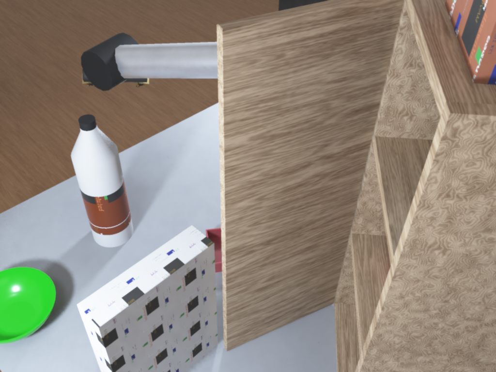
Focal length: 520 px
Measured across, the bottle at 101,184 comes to 8.4 cm.
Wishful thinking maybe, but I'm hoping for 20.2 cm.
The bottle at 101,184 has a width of 8.4 cm.
